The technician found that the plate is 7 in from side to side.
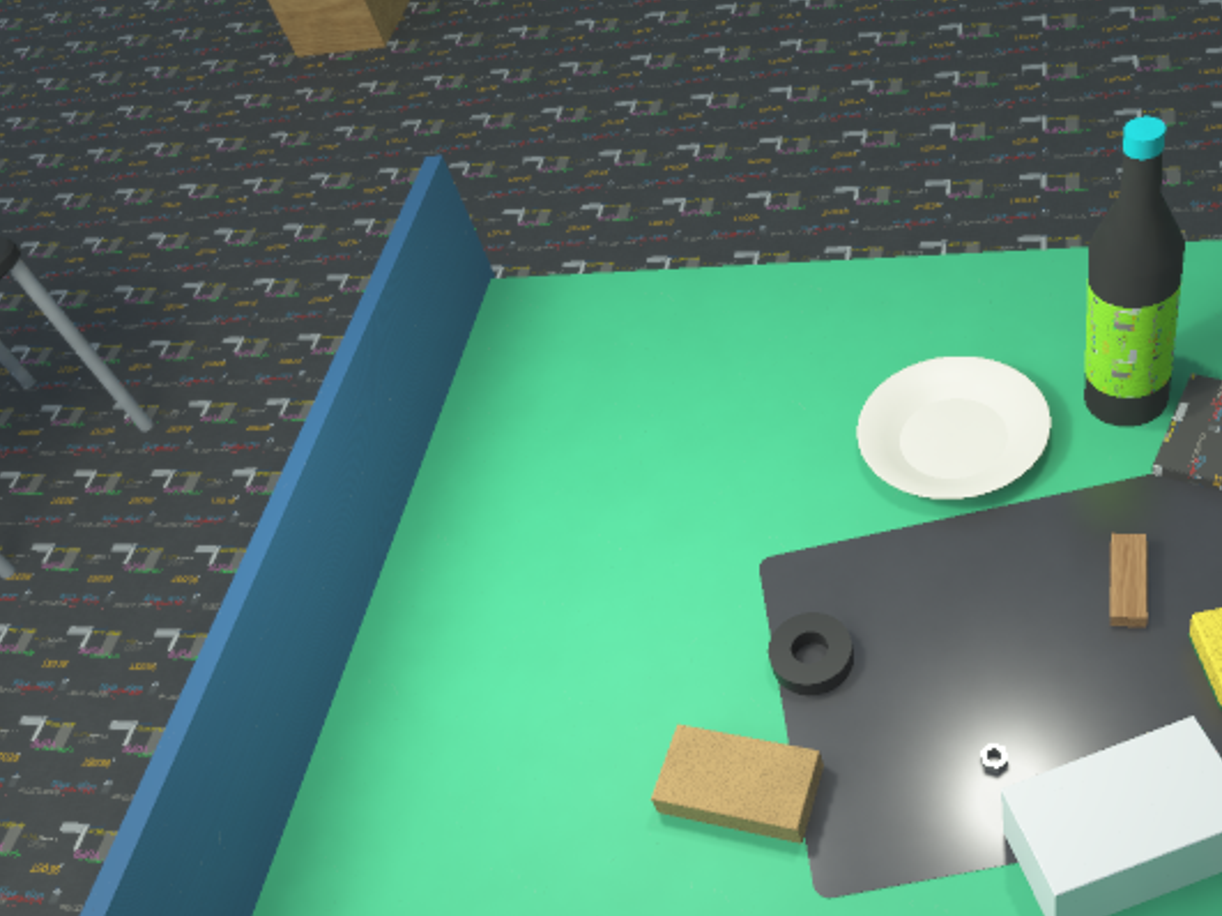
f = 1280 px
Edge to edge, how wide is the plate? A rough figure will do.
It's 7 in.
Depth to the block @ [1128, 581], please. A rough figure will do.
43 in from the camera.
